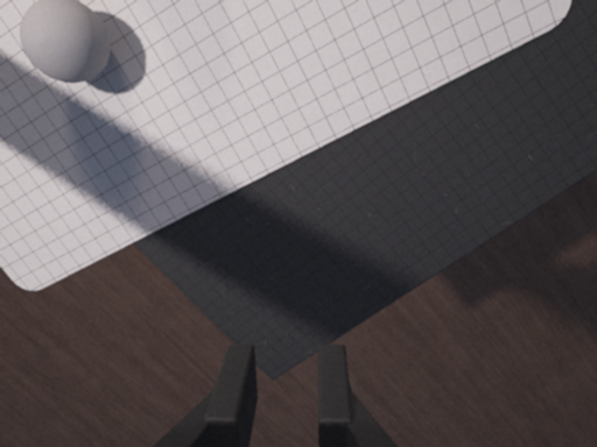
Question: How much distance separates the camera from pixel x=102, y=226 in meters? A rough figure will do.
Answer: 0.3 m

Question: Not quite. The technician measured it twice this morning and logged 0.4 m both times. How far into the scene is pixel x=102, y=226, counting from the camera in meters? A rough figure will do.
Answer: 0.4 m

